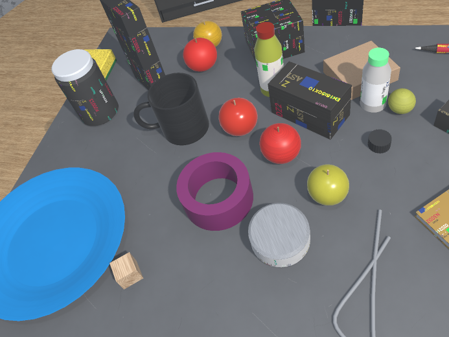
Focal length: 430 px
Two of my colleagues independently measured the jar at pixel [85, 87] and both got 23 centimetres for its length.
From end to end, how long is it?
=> 23 centimetres.
